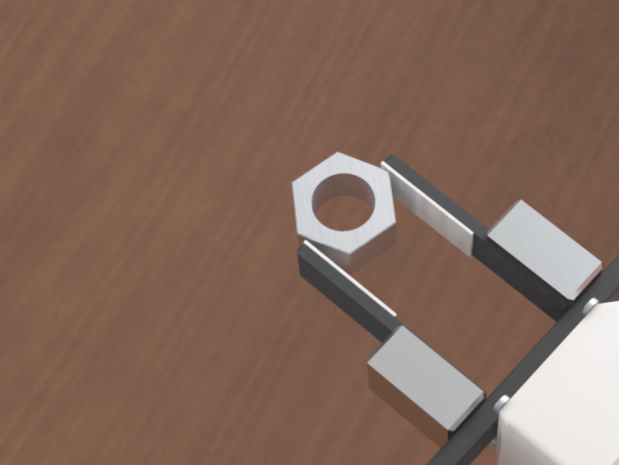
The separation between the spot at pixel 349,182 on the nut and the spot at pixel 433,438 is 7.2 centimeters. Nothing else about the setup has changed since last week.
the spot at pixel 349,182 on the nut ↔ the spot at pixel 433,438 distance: 7.2 centimeters
